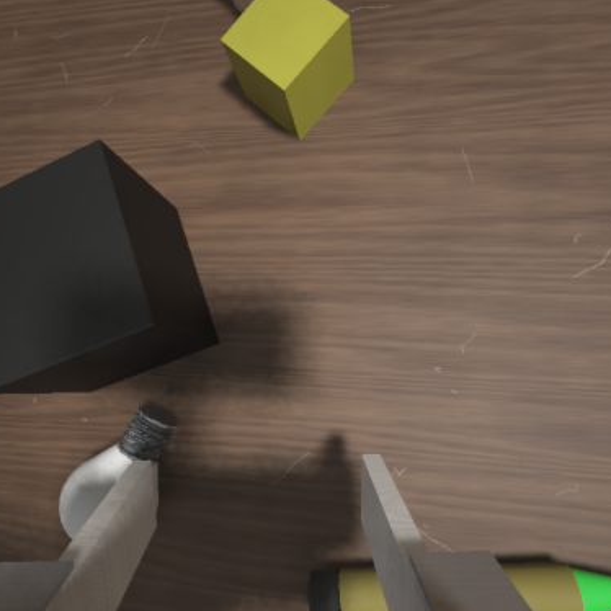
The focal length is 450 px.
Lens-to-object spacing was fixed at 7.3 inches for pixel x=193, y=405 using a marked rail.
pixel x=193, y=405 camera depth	7.3 inches
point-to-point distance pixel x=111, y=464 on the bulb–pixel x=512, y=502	5.7 inches
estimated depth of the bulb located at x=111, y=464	6.2 inches
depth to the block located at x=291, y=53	6.7 inches
